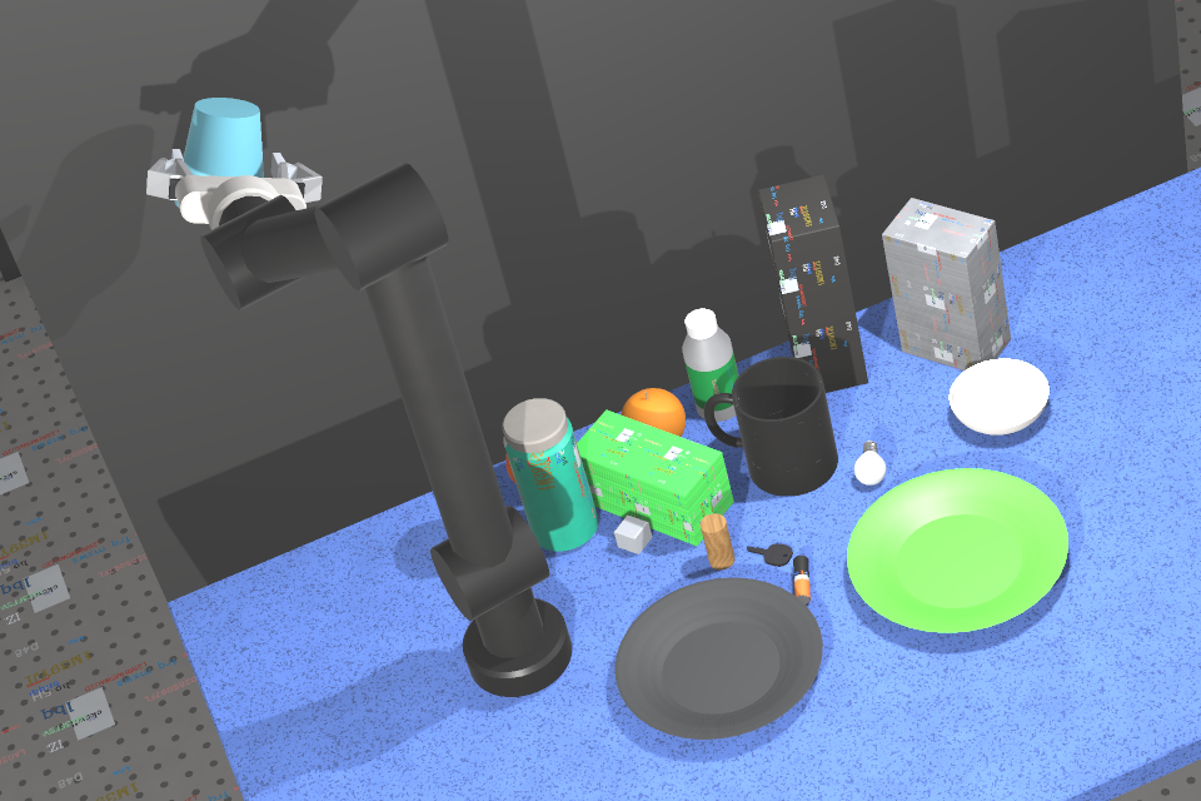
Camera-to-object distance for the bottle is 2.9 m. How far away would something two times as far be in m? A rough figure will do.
5.8

